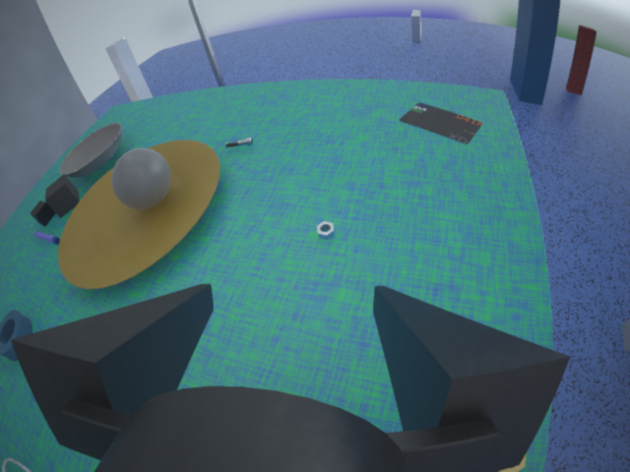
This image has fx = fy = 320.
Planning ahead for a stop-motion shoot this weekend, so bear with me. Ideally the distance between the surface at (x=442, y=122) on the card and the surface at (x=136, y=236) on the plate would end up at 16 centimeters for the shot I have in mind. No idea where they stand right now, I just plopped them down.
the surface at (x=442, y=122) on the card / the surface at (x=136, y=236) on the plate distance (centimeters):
35.3
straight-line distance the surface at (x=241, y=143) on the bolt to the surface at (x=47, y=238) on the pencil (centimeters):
29.1
